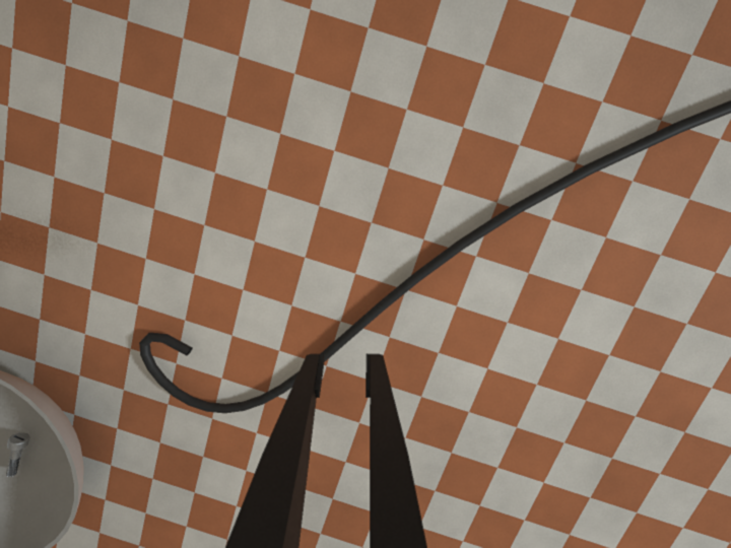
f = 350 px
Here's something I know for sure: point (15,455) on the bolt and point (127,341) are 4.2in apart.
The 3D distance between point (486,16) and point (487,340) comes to 6.2in.
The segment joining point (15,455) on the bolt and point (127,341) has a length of 4.2in.
